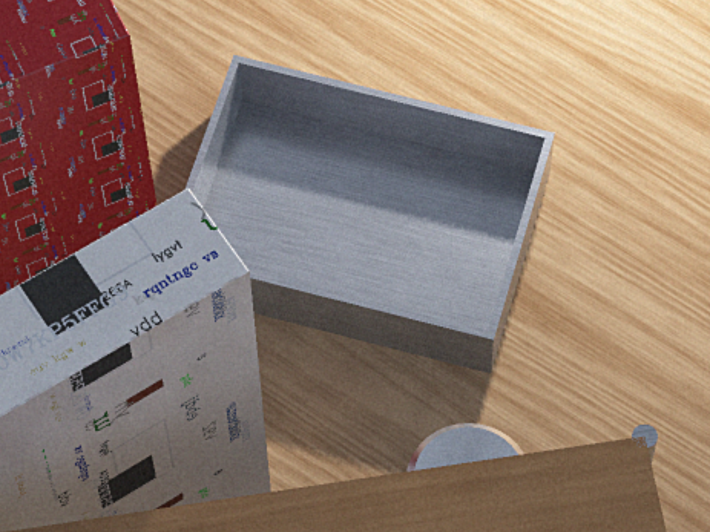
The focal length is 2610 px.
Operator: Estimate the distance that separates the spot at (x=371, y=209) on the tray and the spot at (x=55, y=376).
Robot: 41 cm
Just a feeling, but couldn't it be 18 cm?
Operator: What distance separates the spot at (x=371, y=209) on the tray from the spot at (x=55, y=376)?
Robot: 41 cm
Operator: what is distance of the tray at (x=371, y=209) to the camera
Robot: 157 cm
